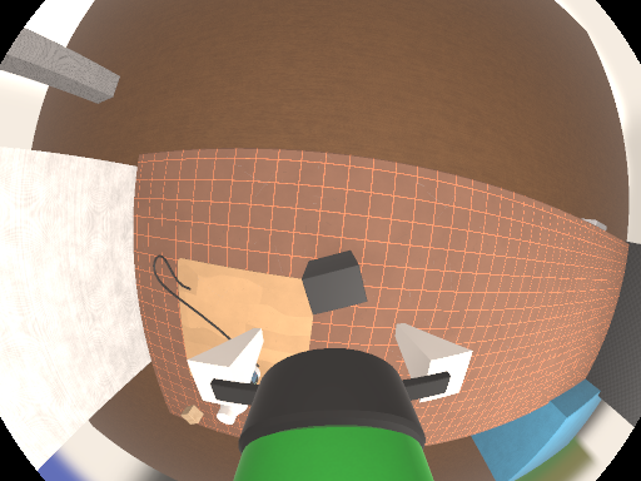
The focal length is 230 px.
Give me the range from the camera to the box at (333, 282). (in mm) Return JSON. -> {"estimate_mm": 261}
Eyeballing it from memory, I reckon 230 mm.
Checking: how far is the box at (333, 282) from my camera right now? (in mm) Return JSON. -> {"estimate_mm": 261}
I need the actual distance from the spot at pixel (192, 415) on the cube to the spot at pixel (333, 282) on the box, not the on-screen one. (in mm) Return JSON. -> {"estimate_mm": 542}
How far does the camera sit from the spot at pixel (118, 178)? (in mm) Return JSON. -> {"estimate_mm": 475}
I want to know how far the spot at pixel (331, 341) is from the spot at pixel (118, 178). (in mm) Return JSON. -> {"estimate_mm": 733}
